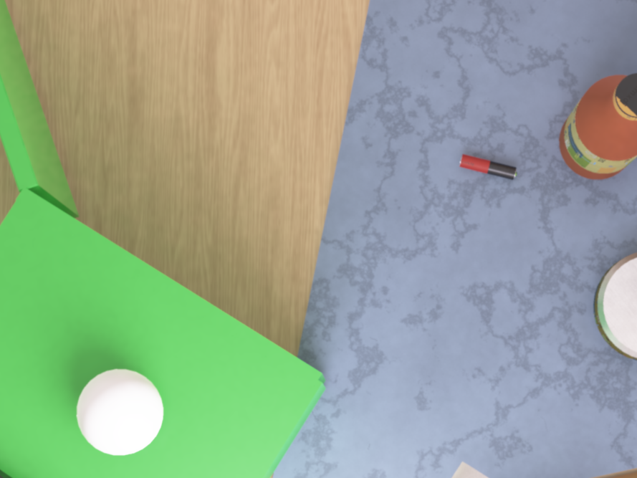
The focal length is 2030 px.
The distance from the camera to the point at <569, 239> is 1.6m.
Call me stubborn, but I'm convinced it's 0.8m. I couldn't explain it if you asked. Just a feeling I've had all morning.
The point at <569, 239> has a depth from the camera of 1.6m.
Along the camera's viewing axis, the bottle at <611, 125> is 1.4m out.
